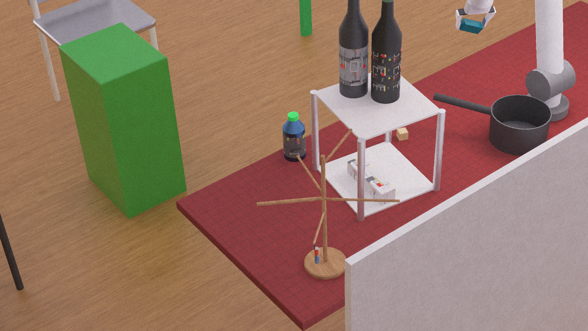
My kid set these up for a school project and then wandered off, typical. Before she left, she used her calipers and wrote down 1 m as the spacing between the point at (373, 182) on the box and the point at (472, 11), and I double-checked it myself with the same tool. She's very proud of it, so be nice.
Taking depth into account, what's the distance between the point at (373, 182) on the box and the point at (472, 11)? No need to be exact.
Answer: 1 m
